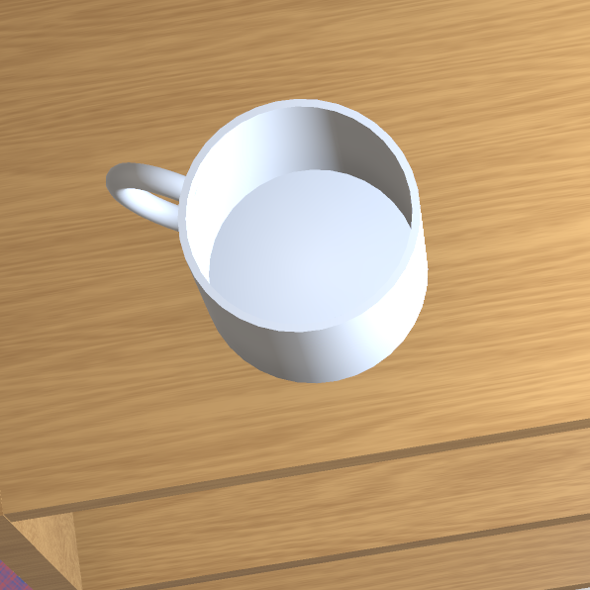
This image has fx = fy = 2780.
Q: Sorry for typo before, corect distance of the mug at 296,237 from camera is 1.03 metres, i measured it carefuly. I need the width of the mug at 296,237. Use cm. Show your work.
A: Distance = 103.0 cm (your figure)
Edges: (203, 298), (397, 146)
Size in pixels = sqrt((397 - 203)**2 + (298 - 146)**2) = 246 px
Real size = distance * size in pixels / focal length = 103.0 * 246 / 2780 = 9.1 cm
